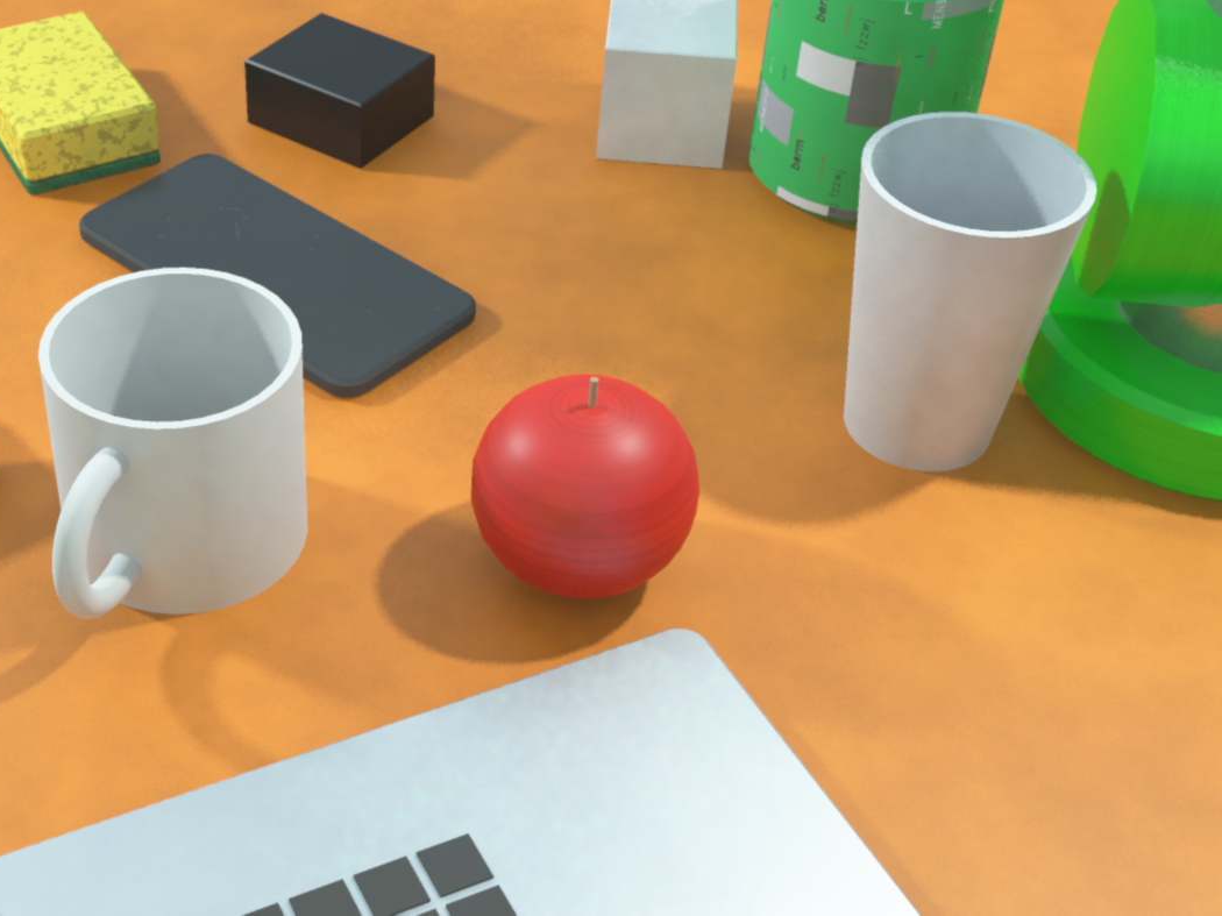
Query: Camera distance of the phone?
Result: It's 75.1 cm away.
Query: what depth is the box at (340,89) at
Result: 80.2 cm or so.
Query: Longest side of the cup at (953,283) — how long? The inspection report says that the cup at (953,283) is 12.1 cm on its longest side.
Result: According to the information above, 12.1 cm.
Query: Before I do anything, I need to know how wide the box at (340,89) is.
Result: 8 cm
